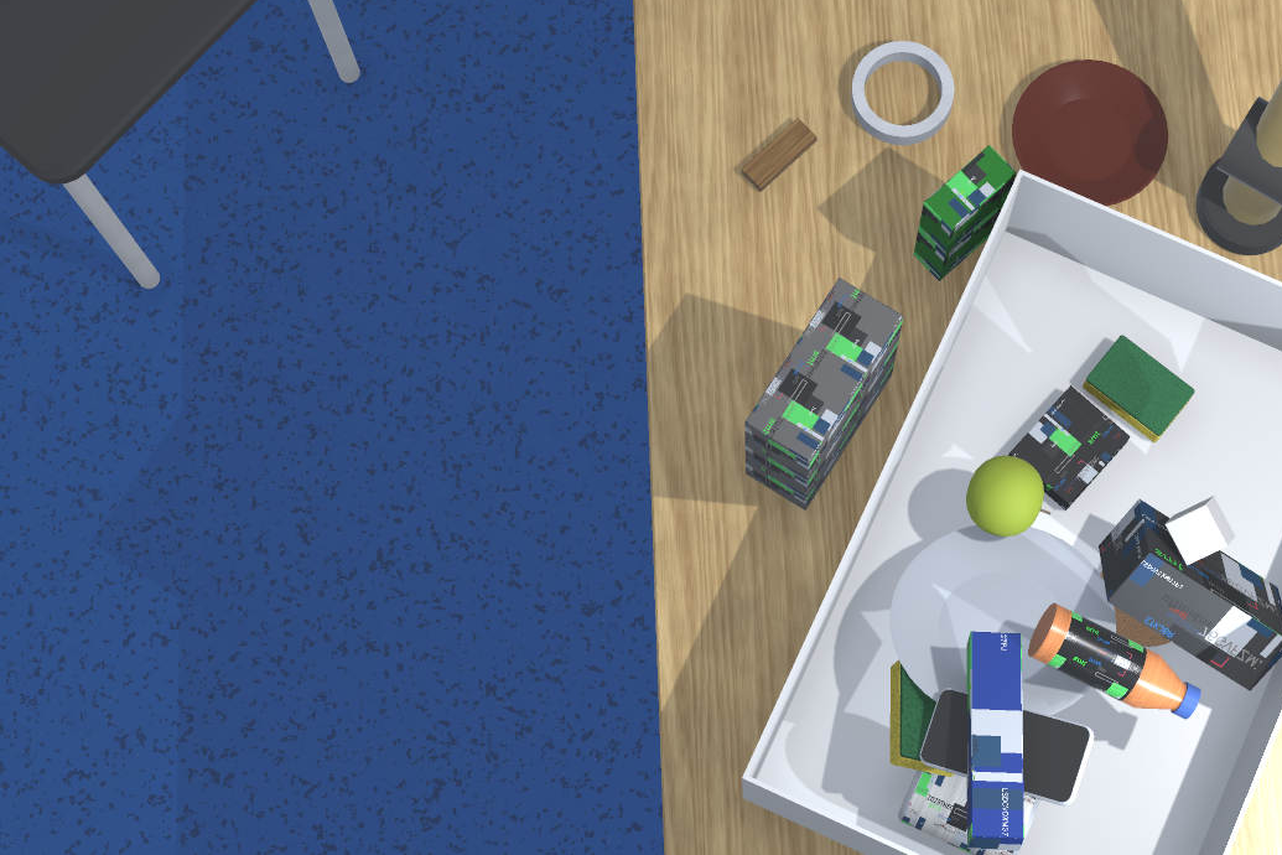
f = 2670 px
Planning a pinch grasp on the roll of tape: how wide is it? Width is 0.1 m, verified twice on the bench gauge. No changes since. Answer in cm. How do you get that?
Real size = 10.0 cm (given)
So the width is 10.0 cm.
